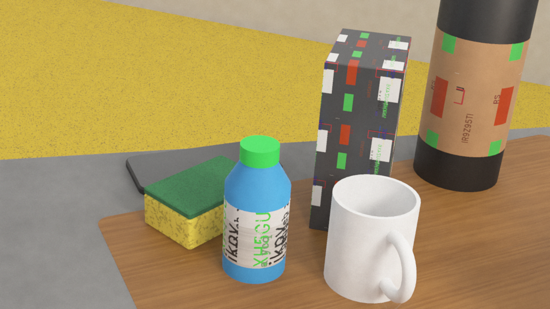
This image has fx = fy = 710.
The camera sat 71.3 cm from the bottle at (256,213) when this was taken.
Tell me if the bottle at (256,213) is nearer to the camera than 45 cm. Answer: No.
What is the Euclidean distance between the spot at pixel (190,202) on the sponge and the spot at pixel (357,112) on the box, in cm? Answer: 21.2 cm.
